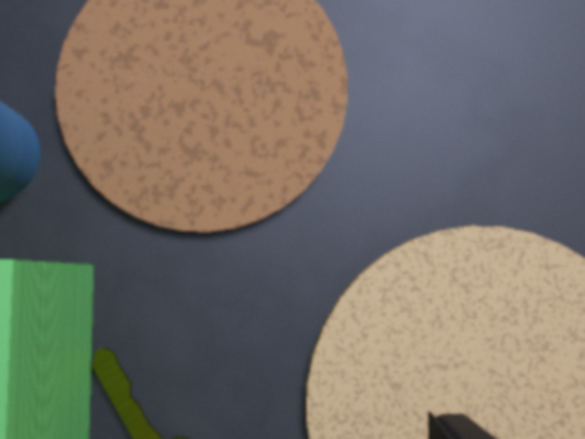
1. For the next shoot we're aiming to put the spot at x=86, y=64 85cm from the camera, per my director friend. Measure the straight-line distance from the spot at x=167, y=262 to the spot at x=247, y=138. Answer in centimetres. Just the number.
4.3
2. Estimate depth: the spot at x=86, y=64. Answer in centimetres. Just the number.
17.1
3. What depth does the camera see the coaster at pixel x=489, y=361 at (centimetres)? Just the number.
17.3
